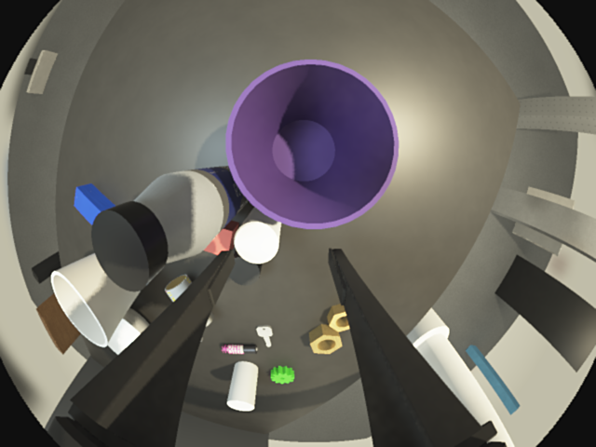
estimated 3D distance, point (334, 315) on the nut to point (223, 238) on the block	14.9 cm
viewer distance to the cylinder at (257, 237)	13.1 cm
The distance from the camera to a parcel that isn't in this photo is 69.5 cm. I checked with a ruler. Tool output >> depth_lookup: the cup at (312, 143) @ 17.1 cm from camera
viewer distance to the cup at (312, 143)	17.1 cm
